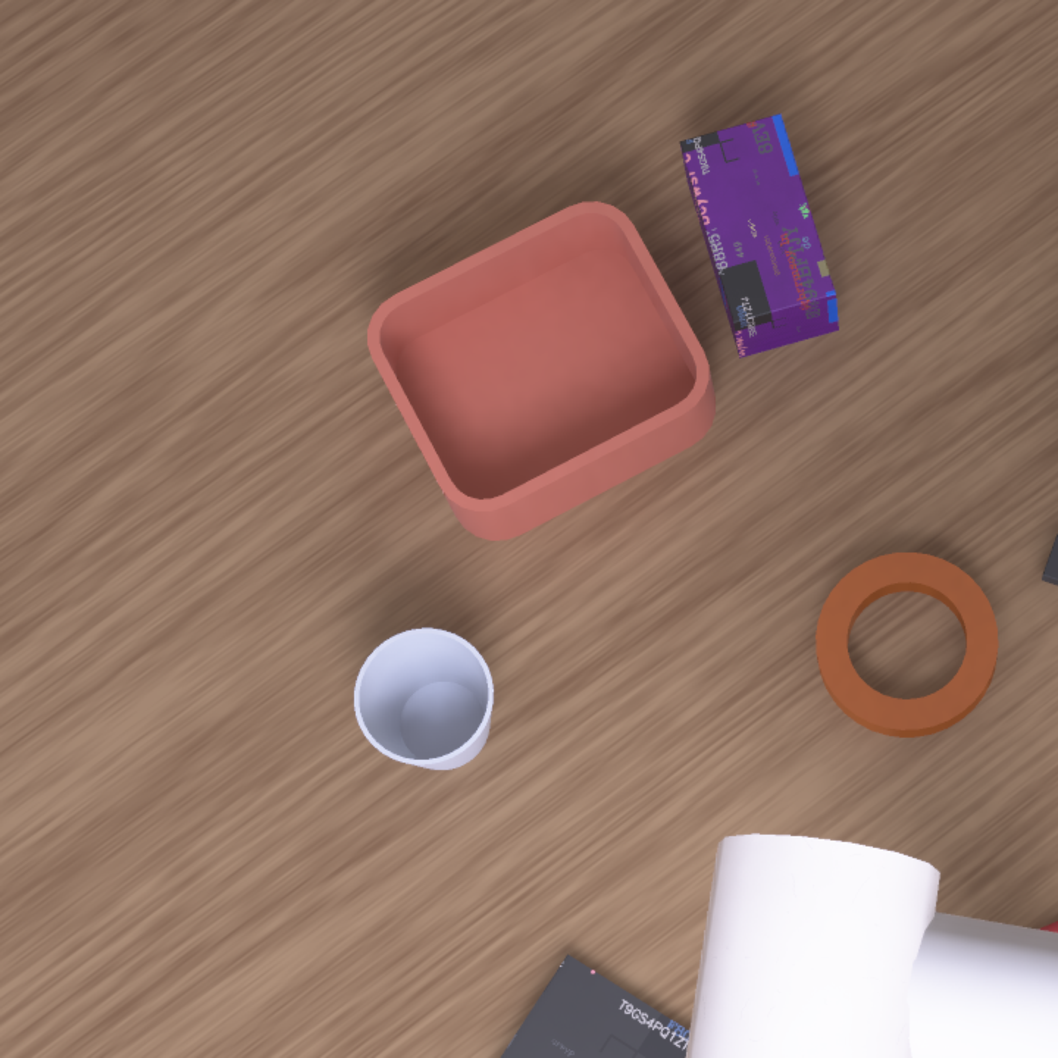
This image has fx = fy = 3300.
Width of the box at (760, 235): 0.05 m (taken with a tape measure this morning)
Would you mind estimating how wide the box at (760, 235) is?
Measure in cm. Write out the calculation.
Real span ≈ 5.0 cm (given)
No estimate is needed, so the answer is 5.0 cm.
